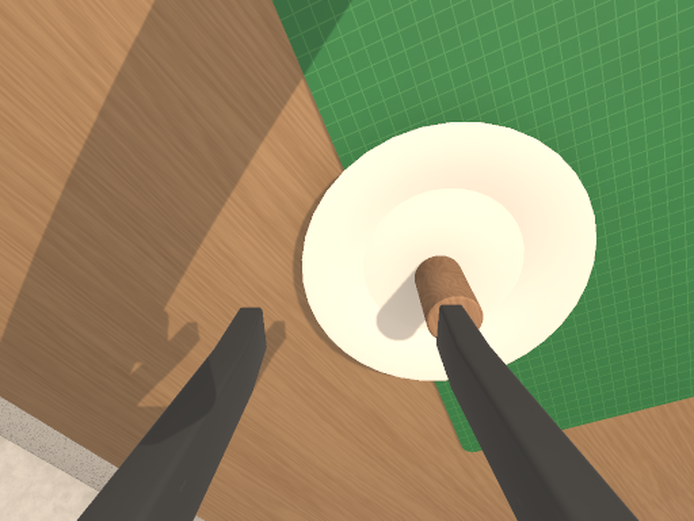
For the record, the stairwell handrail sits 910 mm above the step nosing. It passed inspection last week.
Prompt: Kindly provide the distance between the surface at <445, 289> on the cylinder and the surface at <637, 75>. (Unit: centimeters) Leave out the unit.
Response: 18

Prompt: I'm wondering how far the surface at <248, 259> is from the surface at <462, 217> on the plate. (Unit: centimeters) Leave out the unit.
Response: 16.8

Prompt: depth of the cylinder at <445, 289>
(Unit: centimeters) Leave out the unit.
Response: 26.2

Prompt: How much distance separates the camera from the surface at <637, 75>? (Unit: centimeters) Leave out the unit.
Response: 25

